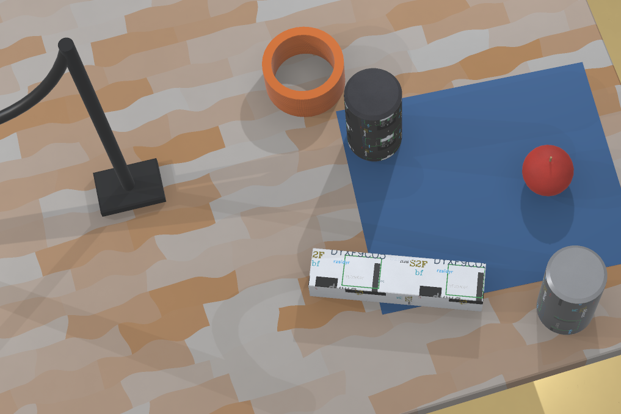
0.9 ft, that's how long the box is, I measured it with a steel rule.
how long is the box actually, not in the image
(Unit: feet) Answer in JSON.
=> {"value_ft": 0.9}
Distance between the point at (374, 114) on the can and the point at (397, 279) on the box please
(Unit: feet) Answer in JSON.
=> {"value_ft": 0.9}
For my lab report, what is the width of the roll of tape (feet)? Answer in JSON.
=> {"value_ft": 0.4}
